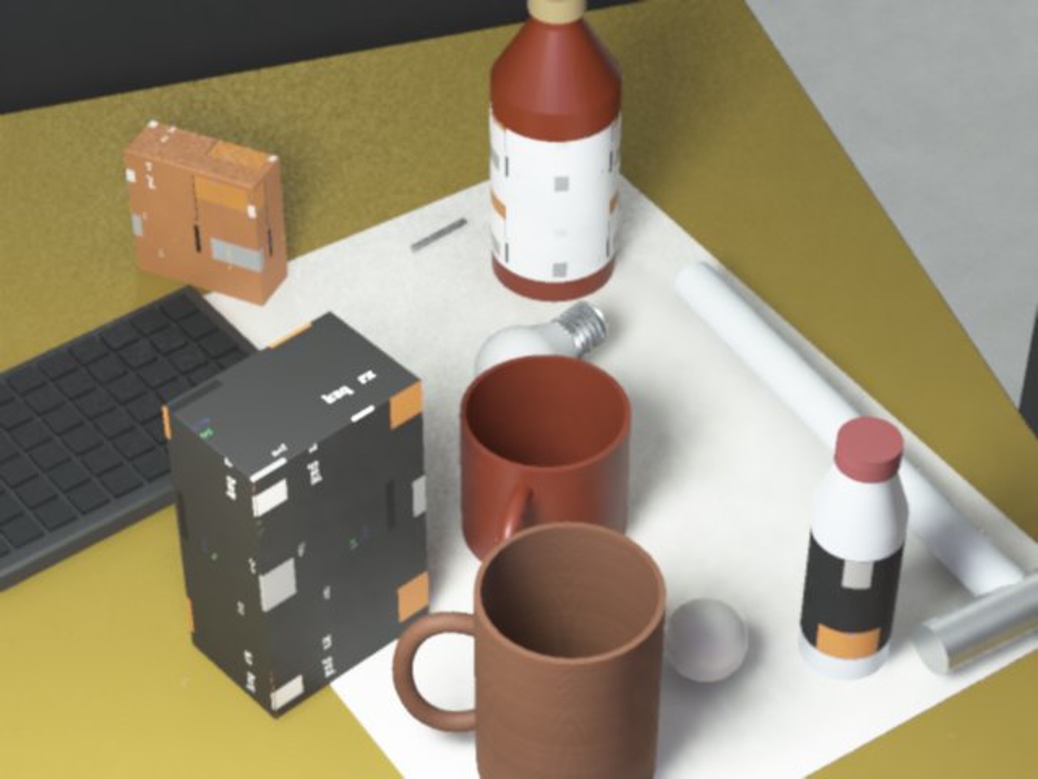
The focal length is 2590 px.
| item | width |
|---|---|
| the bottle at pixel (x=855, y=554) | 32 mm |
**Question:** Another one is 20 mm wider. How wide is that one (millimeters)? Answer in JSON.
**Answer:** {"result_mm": 52}

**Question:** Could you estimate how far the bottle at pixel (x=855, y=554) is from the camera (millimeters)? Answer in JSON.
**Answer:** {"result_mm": 894}

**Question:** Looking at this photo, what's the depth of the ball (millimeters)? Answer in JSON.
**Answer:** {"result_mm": 917}

